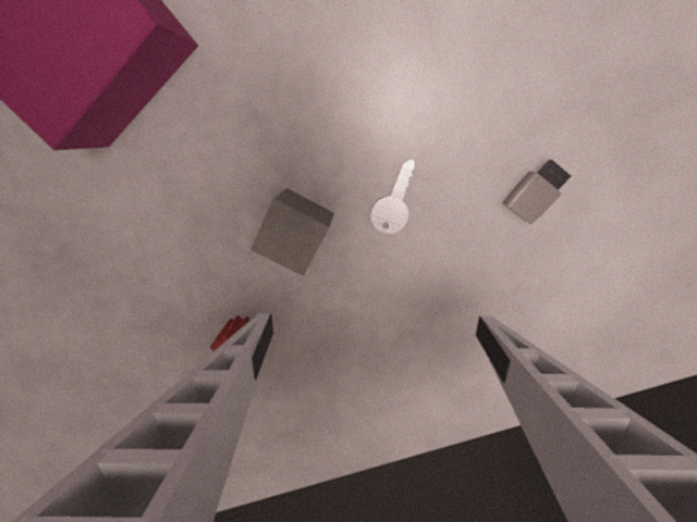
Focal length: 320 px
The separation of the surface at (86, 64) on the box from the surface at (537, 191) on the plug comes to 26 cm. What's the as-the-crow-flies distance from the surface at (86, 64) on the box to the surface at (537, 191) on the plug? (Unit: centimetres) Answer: 26 cm
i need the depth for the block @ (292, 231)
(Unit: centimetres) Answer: 19.4 cm
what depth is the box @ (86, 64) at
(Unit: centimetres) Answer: 15.9 cm
